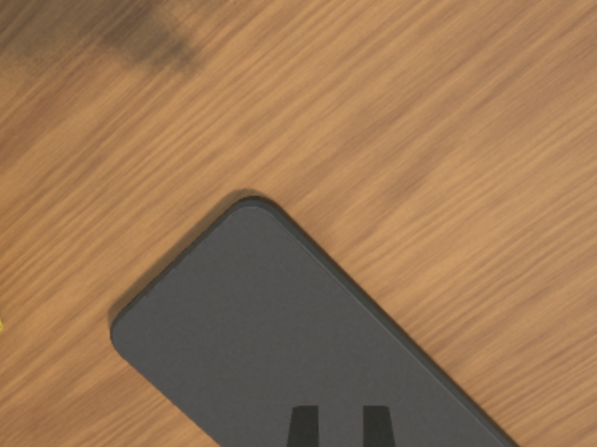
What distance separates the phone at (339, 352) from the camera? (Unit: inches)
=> 10 in
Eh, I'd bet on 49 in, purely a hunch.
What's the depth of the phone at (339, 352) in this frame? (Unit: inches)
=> 10 in
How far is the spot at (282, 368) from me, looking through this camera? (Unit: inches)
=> 10 in
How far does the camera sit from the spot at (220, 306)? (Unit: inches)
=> 10 in
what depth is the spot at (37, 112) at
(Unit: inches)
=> 9 in
